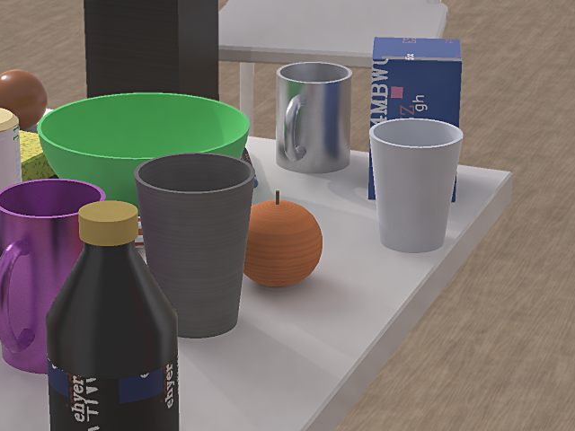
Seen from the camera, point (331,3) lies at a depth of 334 cm.
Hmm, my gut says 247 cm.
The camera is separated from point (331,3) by 334 cm.
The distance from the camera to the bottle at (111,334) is 84 cm.
